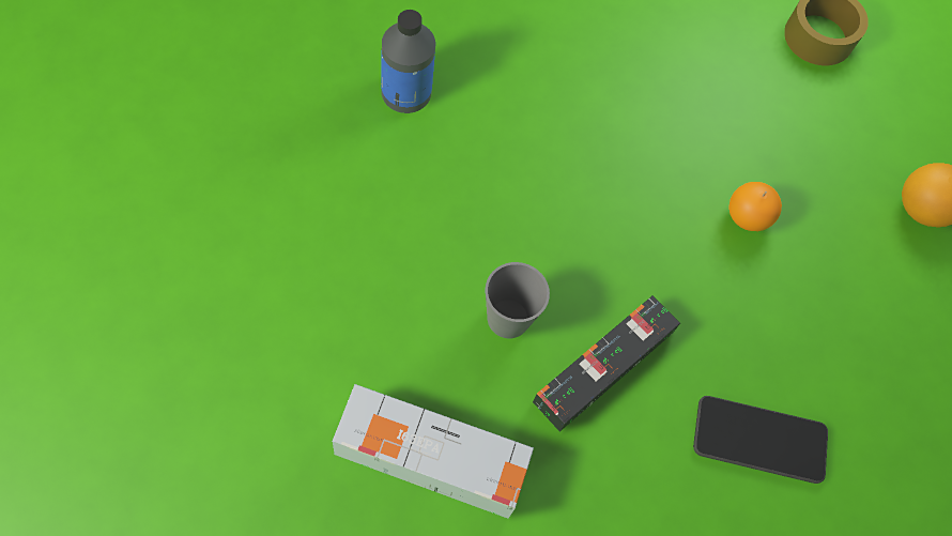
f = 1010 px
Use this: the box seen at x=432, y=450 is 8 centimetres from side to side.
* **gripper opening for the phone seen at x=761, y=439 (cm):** 7.3
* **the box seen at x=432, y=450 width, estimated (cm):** 8
